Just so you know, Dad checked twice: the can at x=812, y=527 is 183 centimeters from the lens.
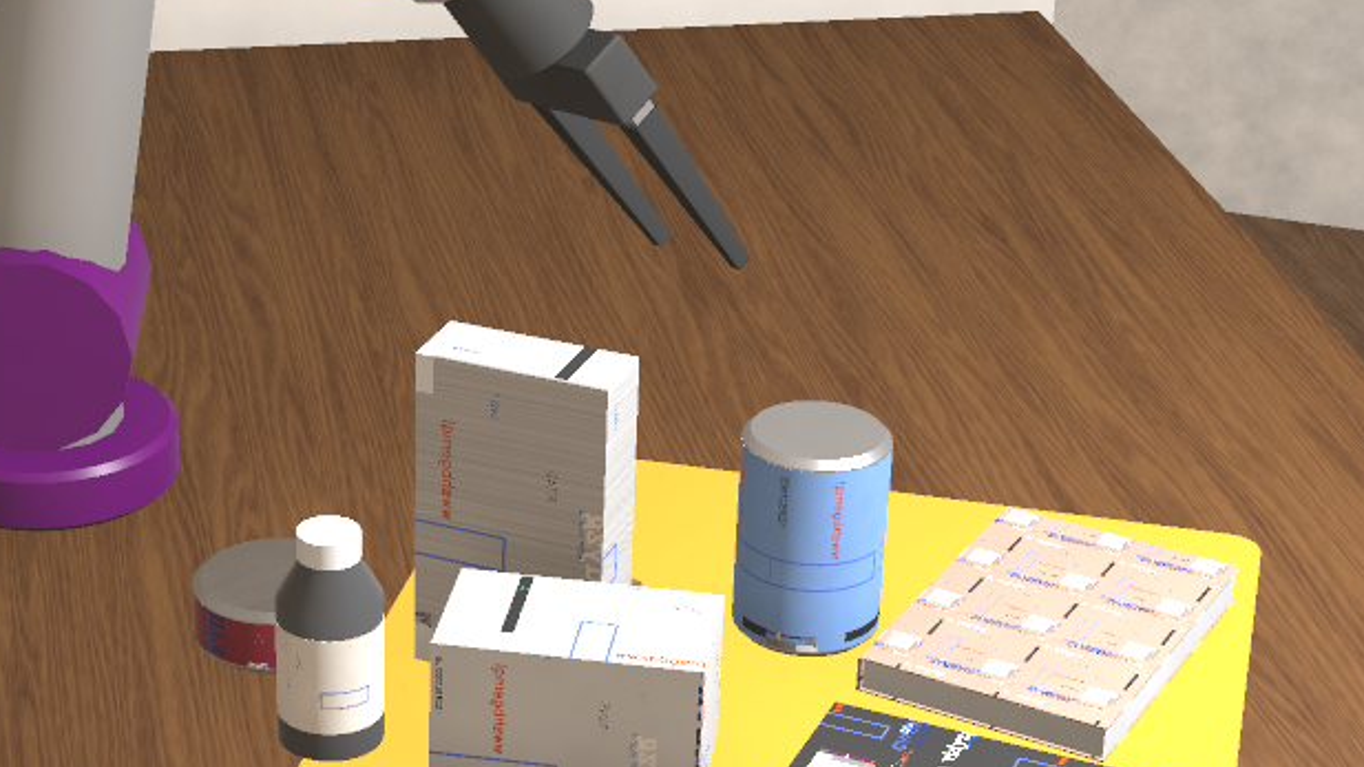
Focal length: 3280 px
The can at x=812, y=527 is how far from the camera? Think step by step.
Distance = 183.0 cm, as given
No estimate is needed, so the answer is 183.0 cm.
